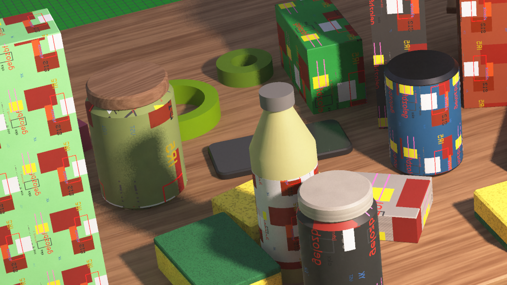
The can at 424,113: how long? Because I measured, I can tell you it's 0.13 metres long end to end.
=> 0.13 metres
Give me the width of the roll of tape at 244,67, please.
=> approx. 0.07 metres
